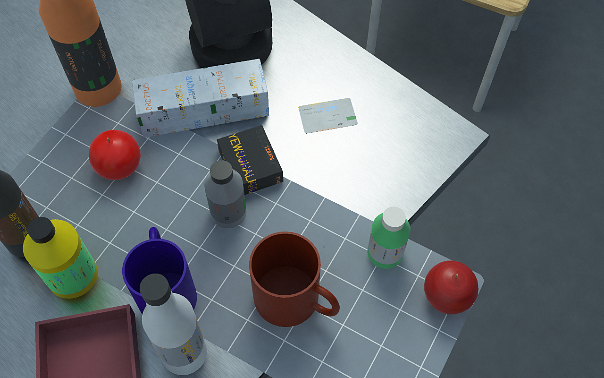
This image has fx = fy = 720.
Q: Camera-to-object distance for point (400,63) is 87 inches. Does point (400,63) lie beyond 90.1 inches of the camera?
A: no
